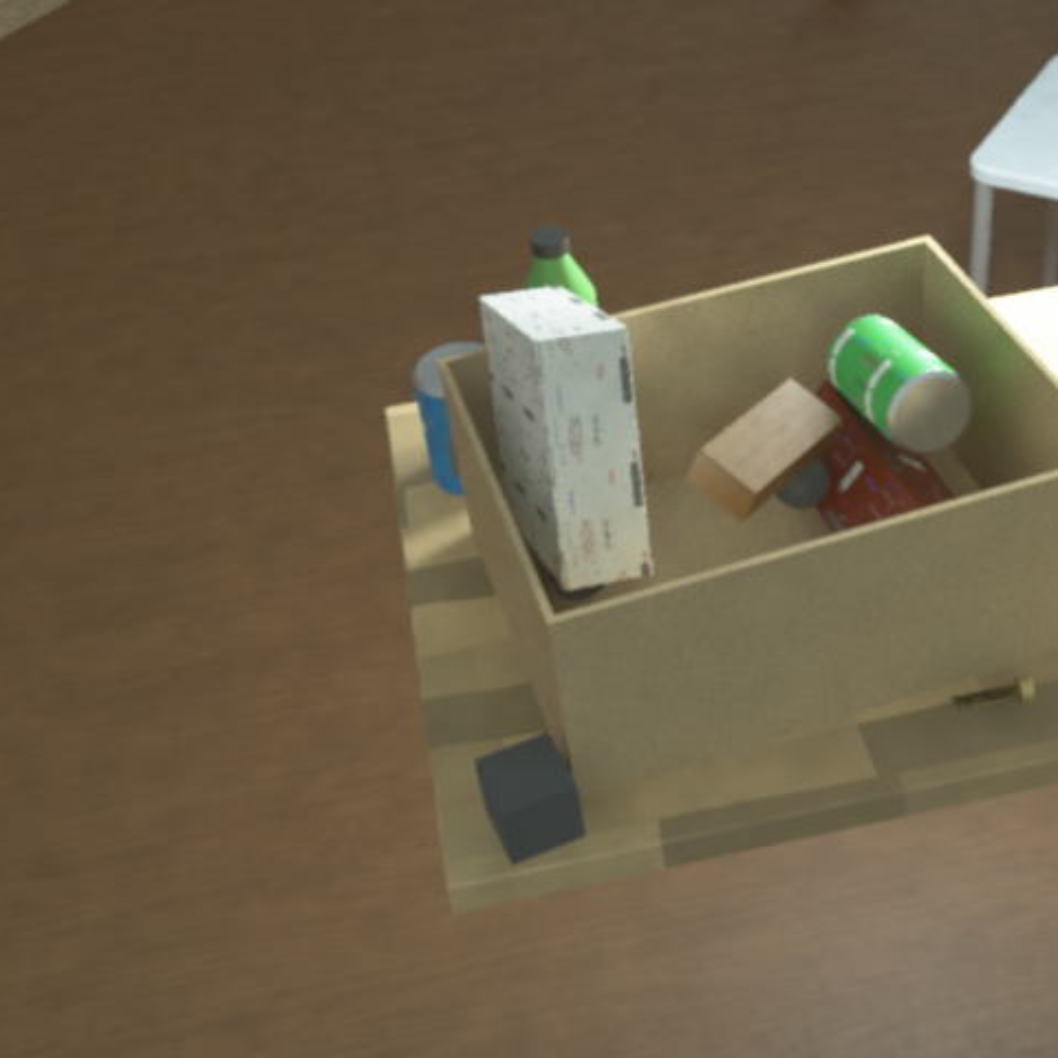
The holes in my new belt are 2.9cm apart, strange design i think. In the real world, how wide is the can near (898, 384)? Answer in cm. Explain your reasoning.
Depth ≈ 117.5 cm
Opposite edges: (867, 418), (927, 353)
Apparent size = √((927 - 867)² + (418 - 353)²) = 88 px
Focal length ≈ 1630 px
Actual size = depth · apparent size / focal length = 117.5 · 88 / 1630 = 6.3 cm
